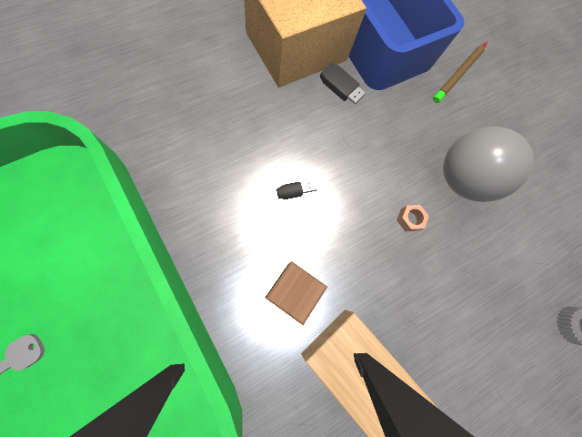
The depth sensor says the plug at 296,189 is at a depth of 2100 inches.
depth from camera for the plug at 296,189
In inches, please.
I think there's been a mix-up: it looks like 8.4 inches, not 2100 inches.

